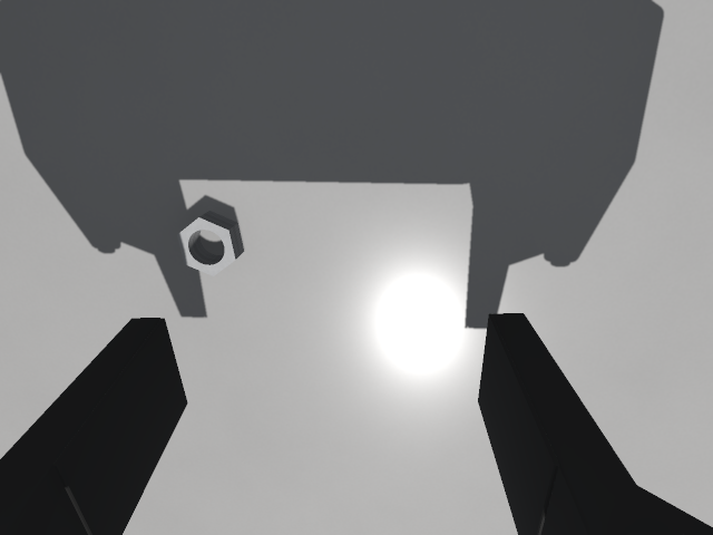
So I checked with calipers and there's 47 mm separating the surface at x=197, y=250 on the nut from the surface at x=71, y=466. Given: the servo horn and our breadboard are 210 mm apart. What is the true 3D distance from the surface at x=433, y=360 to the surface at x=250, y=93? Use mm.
67 mm
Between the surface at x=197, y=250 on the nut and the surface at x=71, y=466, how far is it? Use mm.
47 mm
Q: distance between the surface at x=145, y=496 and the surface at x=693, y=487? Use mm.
141 mm
